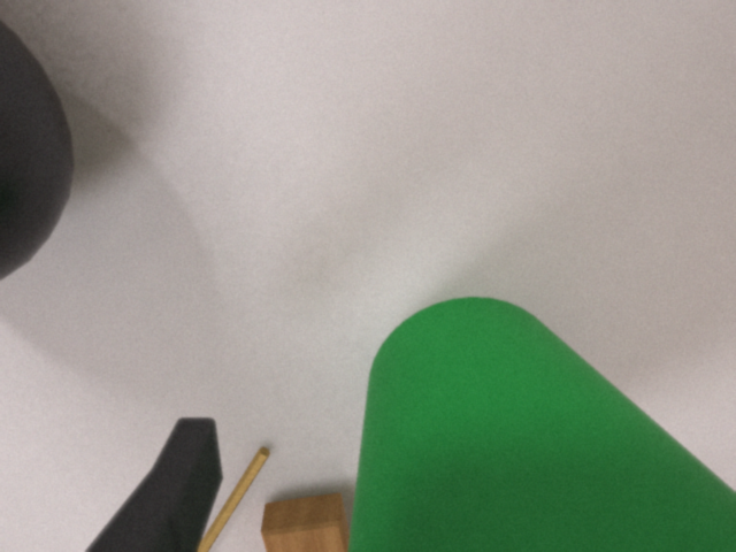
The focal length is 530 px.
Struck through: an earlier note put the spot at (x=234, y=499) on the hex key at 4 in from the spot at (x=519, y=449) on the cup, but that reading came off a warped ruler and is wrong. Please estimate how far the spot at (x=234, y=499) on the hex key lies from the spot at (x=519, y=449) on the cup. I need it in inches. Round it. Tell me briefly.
About 5 in apart.
